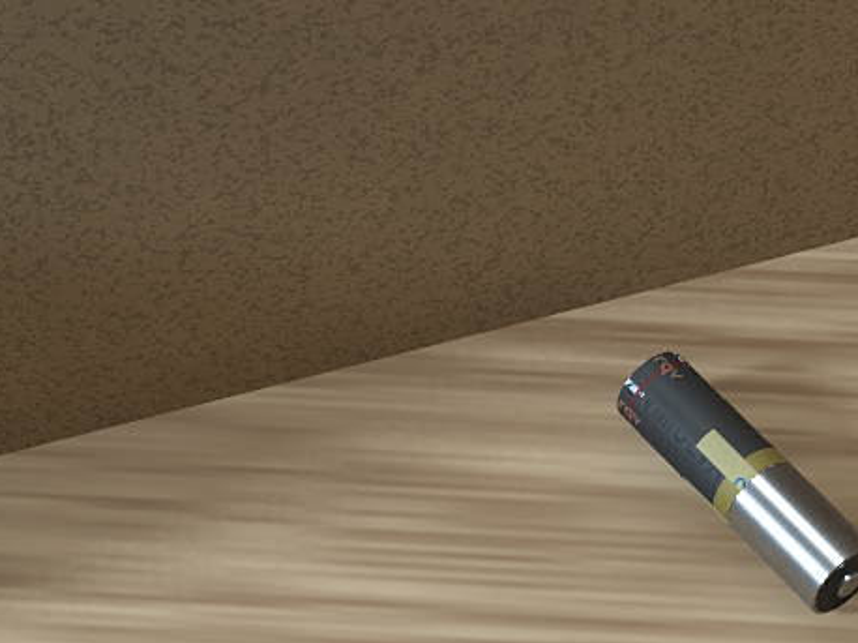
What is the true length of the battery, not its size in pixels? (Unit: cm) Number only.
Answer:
6.8
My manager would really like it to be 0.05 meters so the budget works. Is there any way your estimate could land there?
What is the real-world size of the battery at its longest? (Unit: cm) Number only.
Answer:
6.8
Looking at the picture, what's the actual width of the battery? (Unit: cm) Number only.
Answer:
1.8
